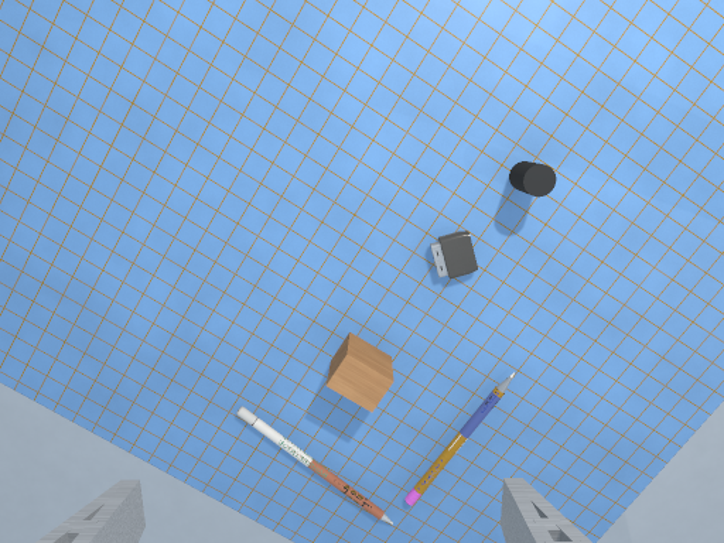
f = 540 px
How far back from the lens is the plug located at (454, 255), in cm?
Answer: 35.1 centimetres
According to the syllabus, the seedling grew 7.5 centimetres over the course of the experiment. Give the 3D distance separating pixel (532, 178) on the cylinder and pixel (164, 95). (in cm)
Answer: 23.3 centimetres
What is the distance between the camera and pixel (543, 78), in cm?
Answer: 33.3 centimetres
